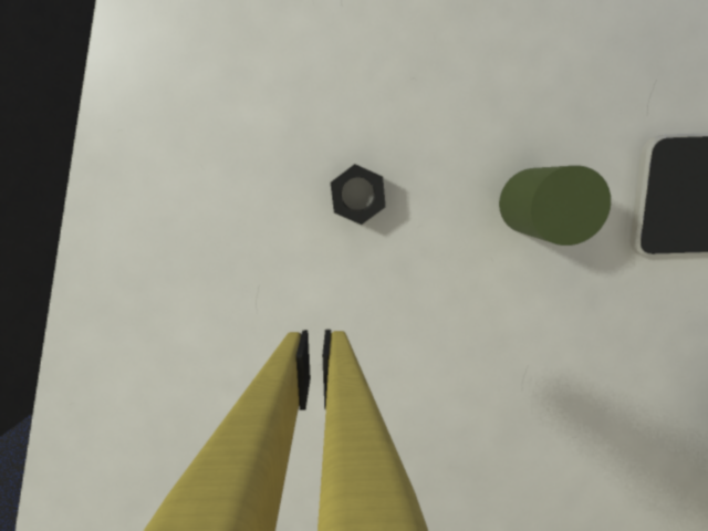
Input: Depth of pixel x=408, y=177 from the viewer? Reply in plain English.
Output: The depth of pixel x=408, y=177 is 24.8 cm.
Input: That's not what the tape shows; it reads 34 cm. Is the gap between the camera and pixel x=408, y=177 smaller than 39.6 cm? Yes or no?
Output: Yes
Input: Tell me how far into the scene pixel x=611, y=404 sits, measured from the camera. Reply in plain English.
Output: The range from the camera to pixel x=611, y=404 is 38.9 cm.
